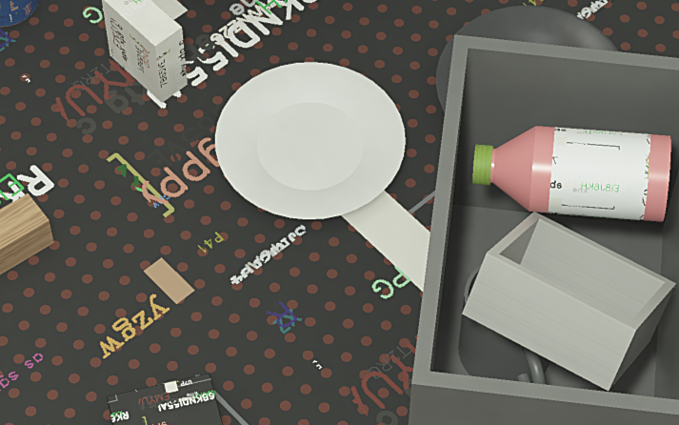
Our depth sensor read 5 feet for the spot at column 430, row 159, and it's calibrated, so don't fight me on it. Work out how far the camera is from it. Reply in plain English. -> I'll go with the given 5 feet.
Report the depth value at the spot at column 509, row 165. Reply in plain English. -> Depth: 4.3 feet.
